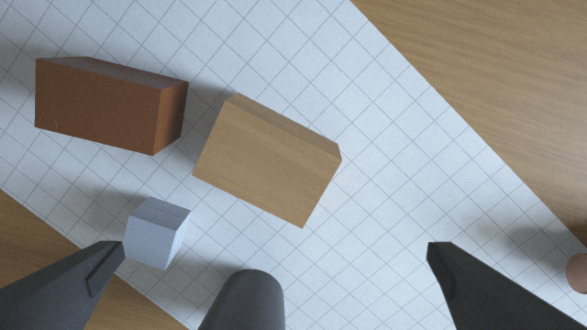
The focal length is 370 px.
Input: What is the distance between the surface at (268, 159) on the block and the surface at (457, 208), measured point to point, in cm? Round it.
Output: Close to 14 cm.
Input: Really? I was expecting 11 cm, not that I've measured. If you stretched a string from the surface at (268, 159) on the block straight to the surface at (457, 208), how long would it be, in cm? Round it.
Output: My estimate is 14 cm.
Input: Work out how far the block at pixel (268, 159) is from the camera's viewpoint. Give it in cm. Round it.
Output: Its depth is about 21 cm.
